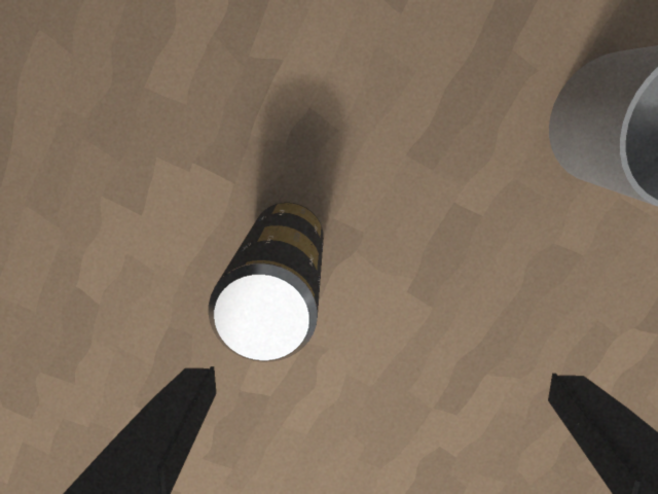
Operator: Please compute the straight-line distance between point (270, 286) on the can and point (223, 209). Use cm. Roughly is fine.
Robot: 14 cm
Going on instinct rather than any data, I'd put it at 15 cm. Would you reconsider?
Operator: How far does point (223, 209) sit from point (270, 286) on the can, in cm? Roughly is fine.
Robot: 14 cm or so.
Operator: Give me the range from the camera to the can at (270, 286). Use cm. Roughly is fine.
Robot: Estimated at 21 cm.
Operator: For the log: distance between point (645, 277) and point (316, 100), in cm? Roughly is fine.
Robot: The distance is about 29 cm.
